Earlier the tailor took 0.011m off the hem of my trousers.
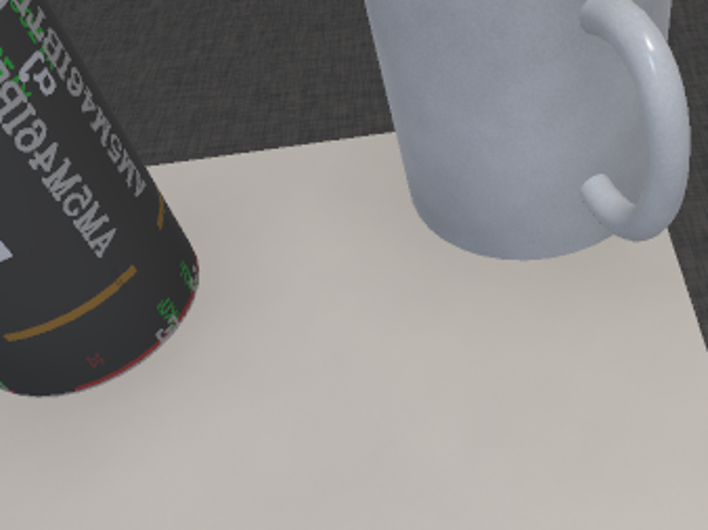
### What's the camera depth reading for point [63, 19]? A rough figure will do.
0.41m

